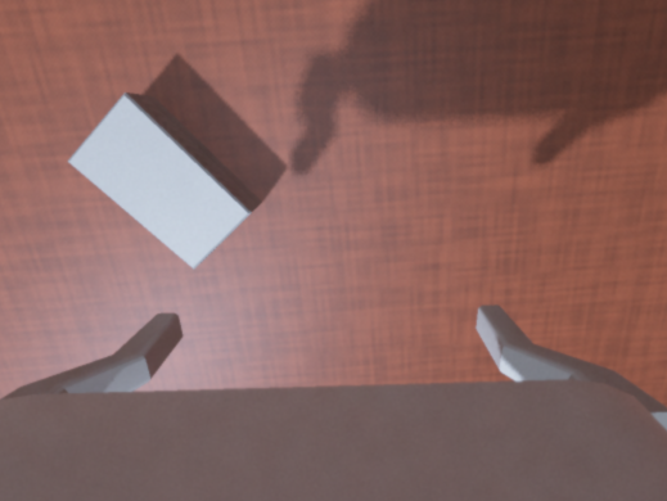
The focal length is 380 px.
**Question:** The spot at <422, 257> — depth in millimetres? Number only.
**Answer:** 204

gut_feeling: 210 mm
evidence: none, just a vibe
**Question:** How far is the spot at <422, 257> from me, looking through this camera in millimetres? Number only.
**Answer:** 204

